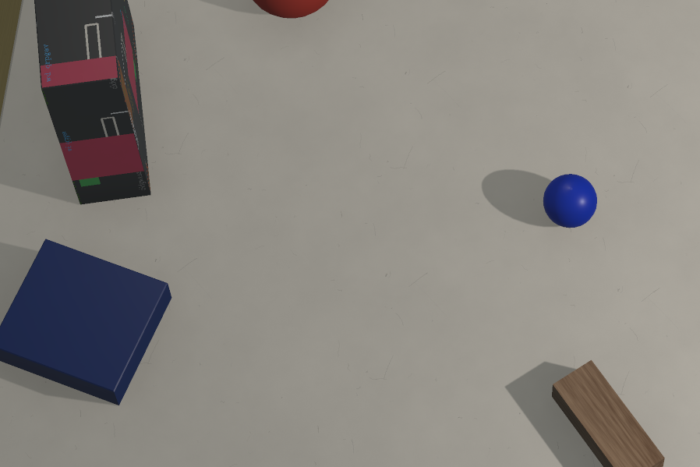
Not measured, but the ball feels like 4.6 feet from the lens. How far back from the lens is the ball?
Close to 6.1 feet.
